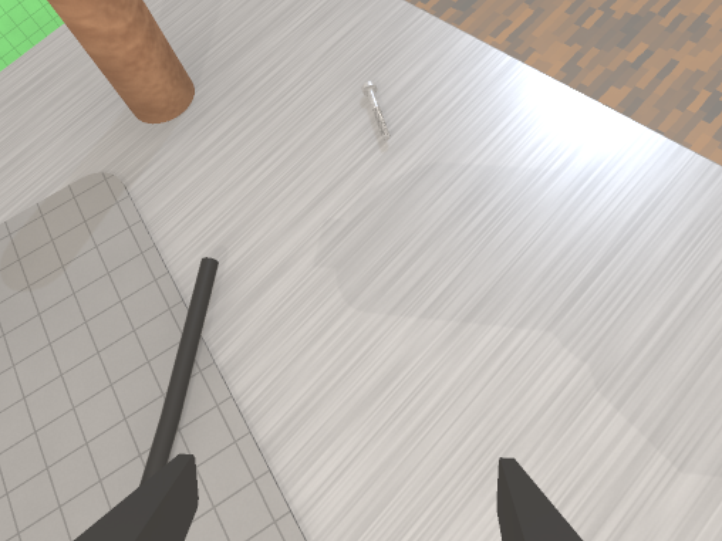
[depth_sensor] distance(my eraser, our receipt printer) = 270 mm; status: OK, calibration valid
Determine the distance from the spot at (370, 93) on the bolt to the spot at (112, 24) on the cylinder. The segment joining the spot at (370, 93) on the bolt and the spot at (112, 24) on the cylinder has a length of 93 mm.
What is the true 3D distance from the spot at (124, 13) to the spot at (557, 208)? The 3D distance between the spot at (124, 13) and the spot at (557, 208) comes to 162 mm.
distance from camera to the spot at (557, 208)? In camera coordinates, the spot at (557, 208) has a depth of 220 mm.
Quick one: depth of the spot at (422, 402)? The depth at the spot at (422, 402) is 200 mm.
